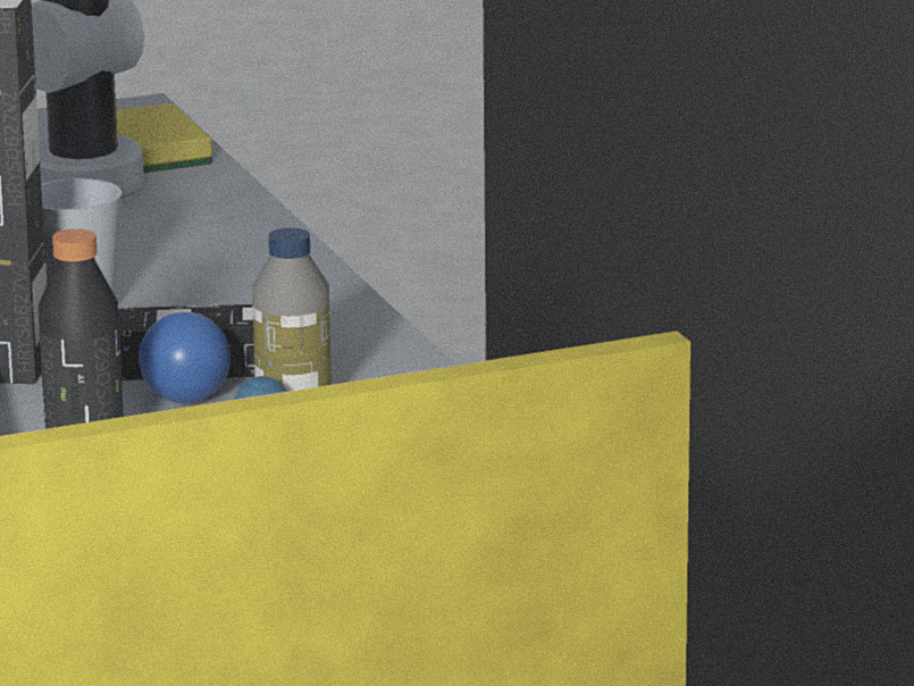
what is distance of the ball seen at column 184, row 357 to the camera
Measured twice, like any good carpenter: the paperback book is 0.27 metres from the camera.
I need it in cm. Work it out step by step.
Real size ≈ 6.5 cm
Edges: (152, 389), (216, 325)
Apparent size = √((216 − 152)² + (389 − 325)²) = 91 px
Focal length ≈ 3470 px
Depth = focal length × real size ÷ apparent size = 3470 × 6.5 ÷ 91 = 247.9 cm
